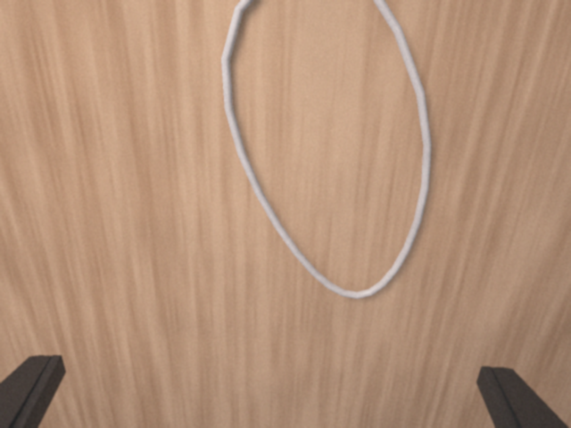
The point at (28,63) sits 0.246 m from the camera.
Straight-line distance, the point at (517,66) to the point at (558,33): 0.022 m.
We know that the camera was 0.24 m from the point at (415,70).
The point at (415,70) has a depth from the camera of 0.24 m.
